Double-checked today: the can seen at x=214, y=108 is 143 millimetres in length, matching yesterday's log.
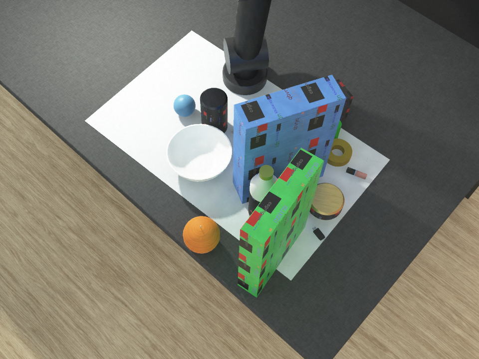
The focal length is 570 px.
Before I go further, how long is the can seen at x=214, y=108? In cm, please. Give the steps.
Physical size ≈ 14.3 cm (given)
So the length is 14.3 cm.
